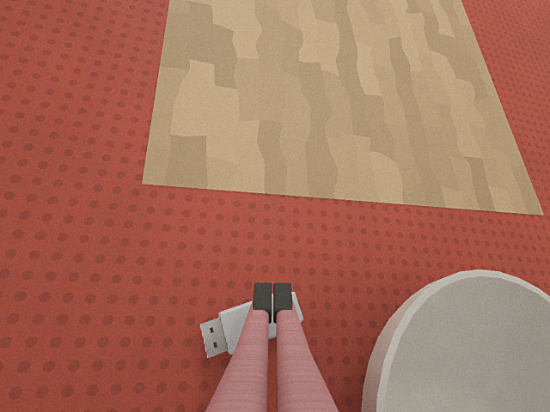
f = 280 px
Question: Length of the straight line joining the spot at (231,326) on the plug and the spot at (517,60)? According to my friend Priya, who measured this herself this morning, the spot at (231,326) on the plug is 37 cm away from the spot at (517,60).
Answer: 37 cm.

